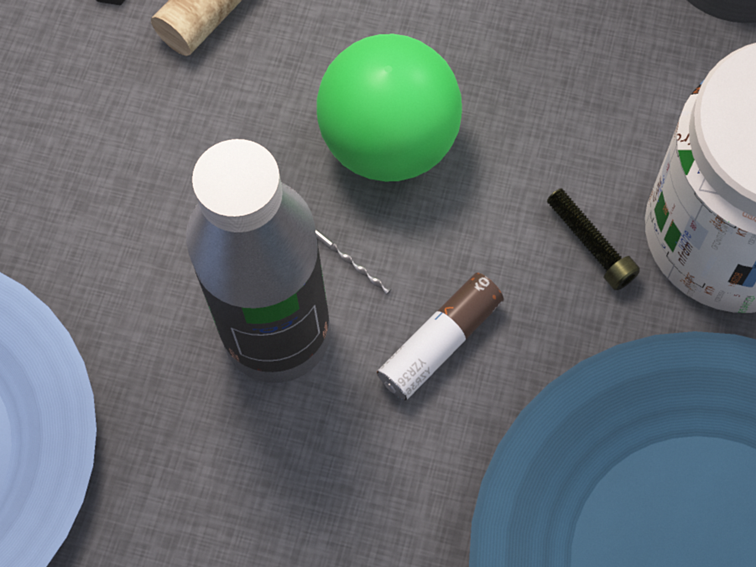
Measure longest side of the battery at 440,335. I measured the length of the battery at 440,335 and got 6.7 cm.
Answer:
6.7 cm.
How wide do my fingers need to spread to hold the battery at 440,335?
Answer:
Approx. 1.8 cm.
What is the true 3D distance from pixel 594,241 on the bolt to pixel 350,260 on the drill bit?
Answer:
Approx. 11.3 cm.
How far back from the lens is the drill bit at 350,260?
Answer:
Approx. 60.2 cm.
